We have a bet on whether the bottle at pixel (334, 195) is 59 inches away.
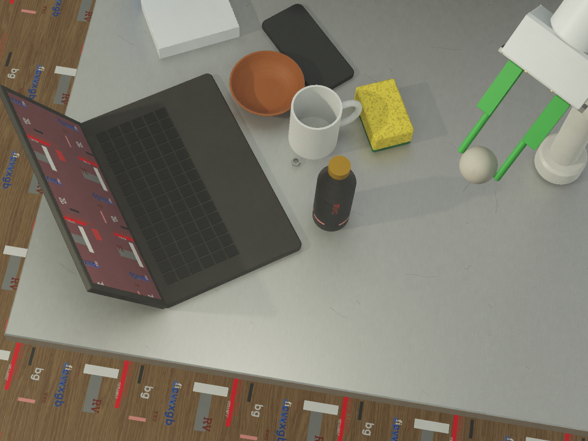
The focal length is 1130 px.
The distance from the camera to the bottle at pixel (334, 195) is 60.2 inches.
